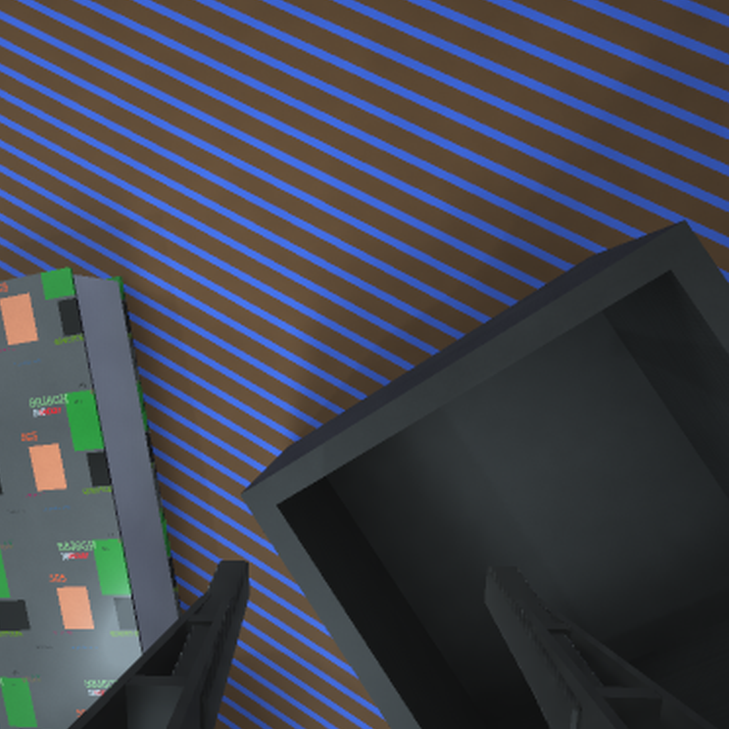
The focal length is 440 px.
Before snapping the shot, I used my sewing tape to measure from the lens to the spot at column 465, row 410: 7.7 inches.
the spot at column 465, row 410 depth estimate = 7.7 inches
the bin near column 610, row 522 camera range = 7.7 inches
